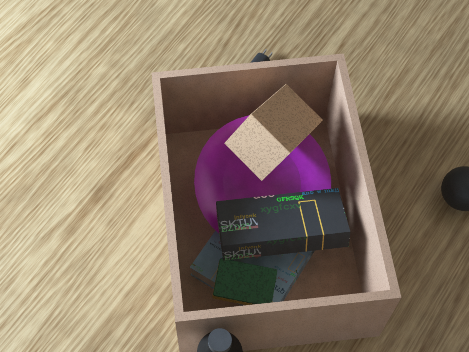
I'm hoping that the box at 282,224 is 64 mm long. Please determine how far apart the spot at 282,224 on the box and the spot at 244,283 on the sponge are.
About 102 mm, straight-line.
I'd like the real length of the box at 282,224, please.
It's 187 mm long.
